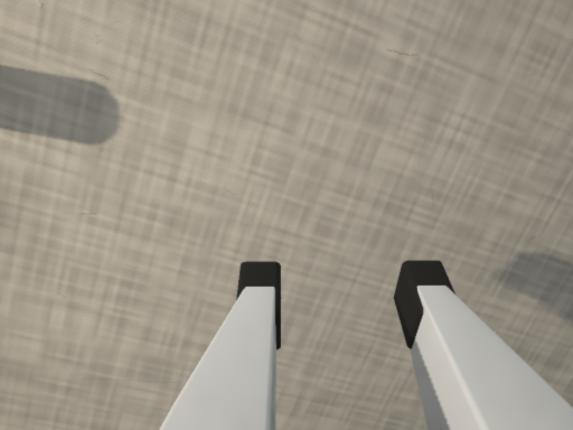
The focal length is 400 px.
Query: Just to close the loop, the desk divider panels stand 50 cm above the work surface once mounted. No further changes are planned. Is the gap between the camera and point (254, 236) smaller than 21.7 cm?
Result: yes
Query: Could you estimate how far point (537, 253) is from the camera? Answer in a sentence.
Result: Along the camera's viewing axis, point (537, 253) is 16.5 cm out.
